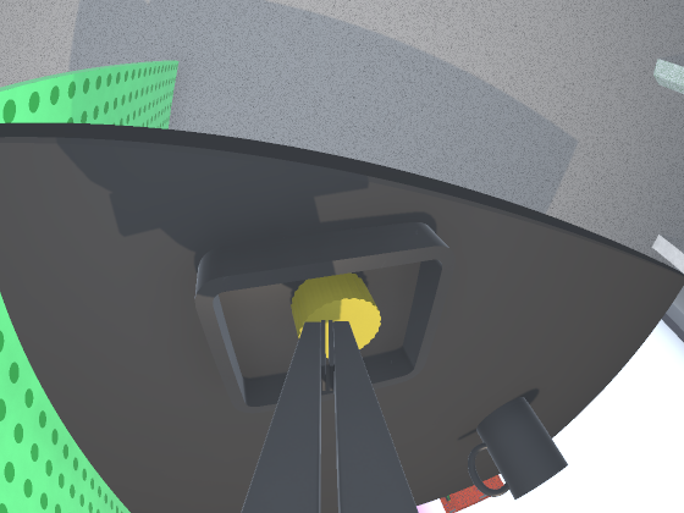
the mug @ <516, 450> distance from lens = 31.3 cm.
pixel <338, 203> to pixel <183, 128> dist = 82.9 cm.
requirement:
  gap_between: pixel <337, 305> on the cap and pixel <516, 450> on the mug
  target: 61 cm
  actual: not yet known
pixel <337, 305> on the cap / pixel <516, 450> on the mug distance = 34.1 cm.
